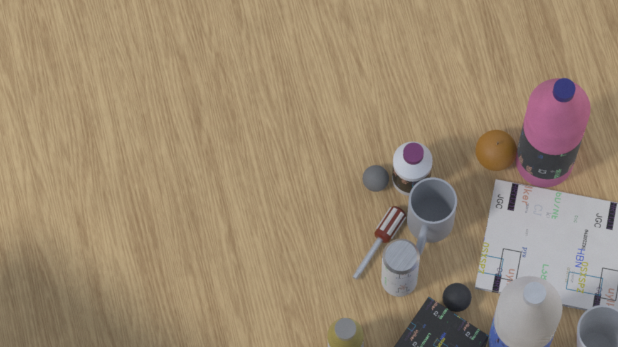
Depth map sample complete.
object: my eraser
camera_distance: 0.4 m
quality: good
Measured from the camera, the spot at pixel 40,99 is 3.14 m away.
